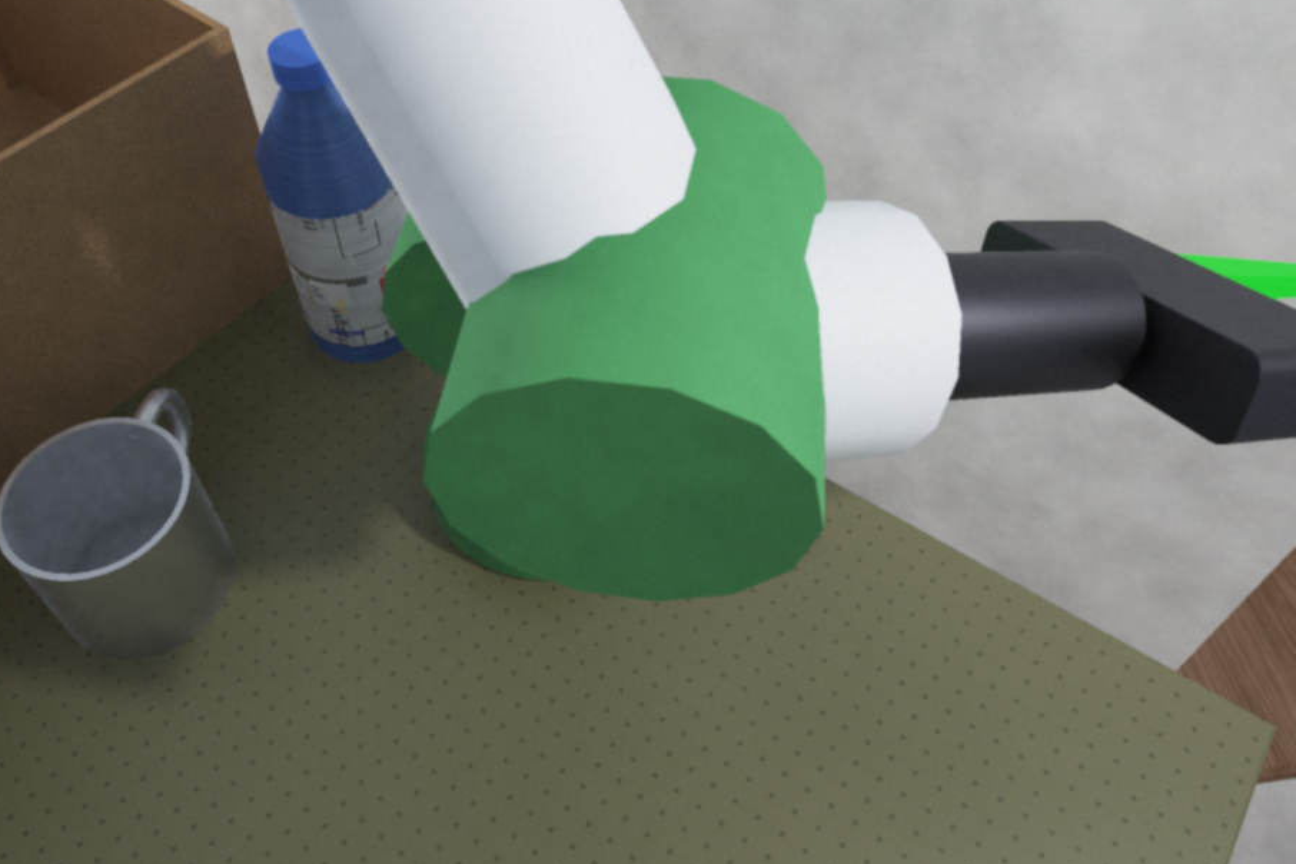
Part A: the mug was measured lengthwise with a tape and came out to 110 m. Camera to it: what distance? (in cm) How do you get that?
110 m can't be right, so I'll go by the picture.
True size ≈ 11.0 cm
Edges: (71, 428), (170, 648)
Size in pixels = √((170 − 71)² + (648 − 428)²) = 241 px
Focal length ≈ 1100 px
Distance = focal length × true size / size in pixels = 1100 × 11.0 / 241 = 50.2 cm
